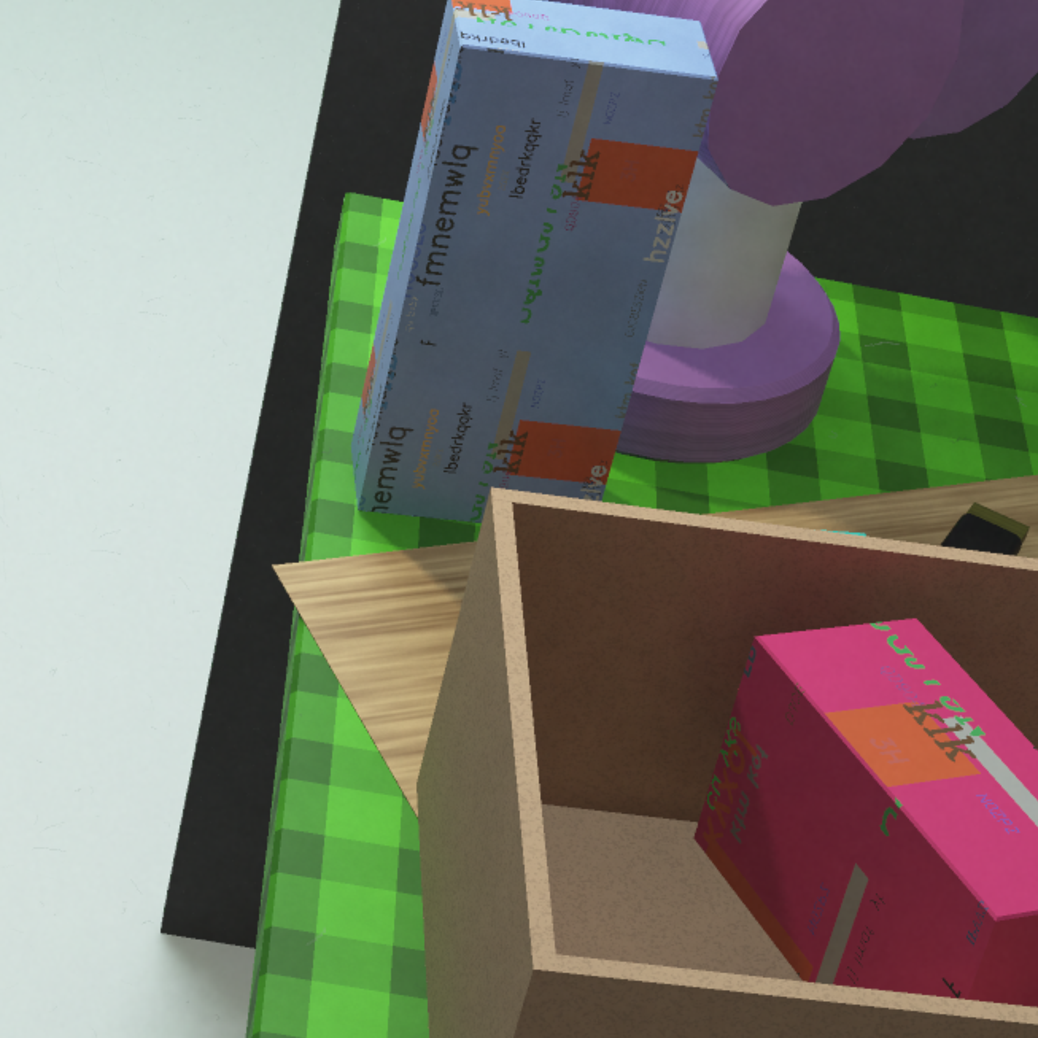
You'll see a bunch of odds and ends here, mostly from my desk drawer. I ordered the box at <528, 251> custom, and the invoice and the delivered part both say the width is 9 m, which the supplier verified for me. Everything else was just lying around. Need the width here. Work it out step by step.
9 m can't be right, so I'll go by the picture.
Depth ≈ 108.7 cm
Edge pixels: (396, 237), (658, 293)
Size in pixels = √((658 − 396)² + (293 − 237)²) = 268 px
Focal length ≈ 3190 px
Actual size = depth × size in pixels ÷ focal length = 108.7 × 268 ÷ 3190 = 9.1 cm
